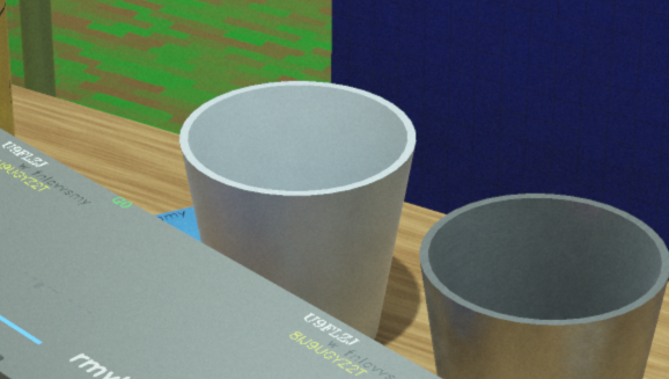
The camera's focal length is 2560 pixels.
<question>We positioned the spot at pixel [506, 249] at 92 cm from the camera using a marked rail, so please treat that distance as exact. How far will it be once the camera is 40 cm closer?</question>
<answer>52 cm</answer>
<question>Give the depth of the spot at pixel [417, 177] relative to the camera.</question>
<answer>150.9 cm</answer>
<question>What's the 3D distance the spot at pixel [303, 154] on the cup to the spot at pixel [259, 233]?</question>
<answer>7.8 cm</answer>
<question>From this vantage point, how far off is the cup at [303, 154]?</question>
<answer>100.8 cm</answer>
